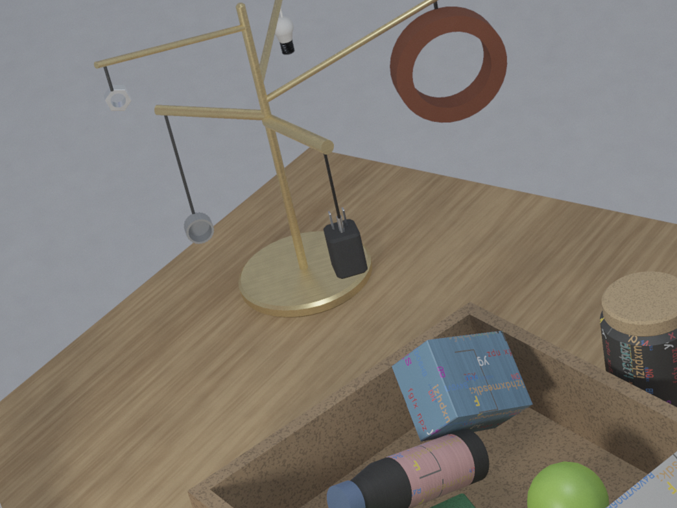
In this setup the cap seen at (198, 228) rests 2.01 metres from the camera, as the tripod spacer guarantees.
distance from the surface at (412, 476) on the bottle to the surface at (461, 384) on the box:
0.11 metres
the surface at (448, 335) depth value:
1.68 metres
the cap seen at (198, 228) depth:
2.01 metres
